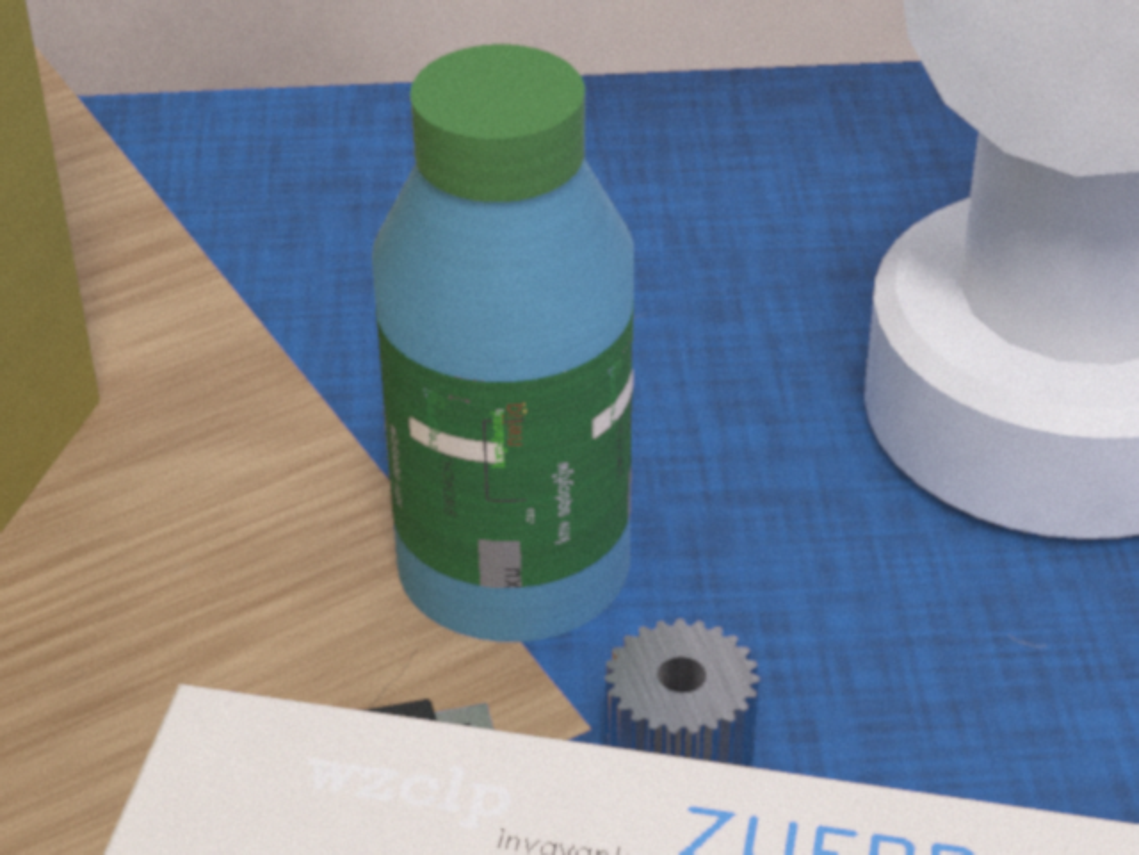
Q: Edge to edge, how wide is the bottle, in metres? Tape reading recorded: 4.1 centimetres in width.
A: 0.041 m
